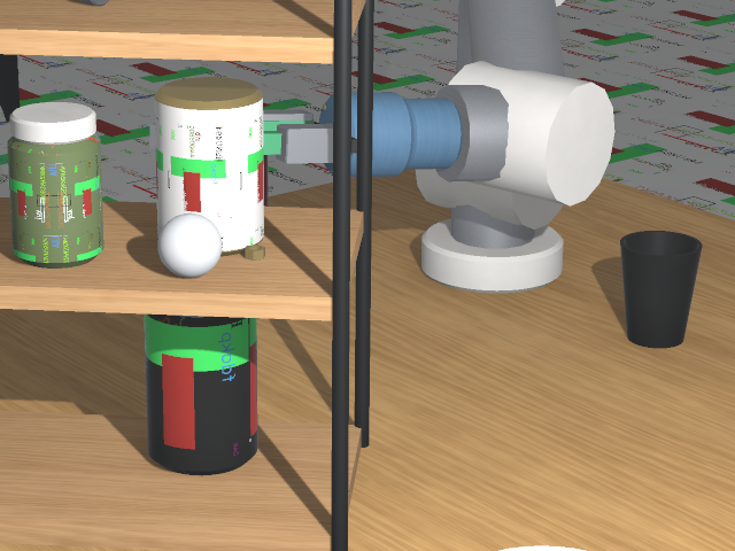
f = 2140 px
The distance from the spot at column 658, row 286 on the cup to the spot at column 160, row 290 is 55 centimetres.
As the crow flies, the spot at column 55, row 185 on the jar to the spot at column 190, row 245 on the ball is 10 centimetres.
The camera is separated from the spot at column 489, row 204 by 194 centimetres.
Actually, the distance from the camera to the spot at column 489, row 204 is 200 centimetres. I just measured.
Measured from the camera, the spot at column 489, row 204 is 200 centimetres away.
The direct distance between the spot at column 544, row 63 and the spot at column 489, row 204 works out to 22 centimetres.
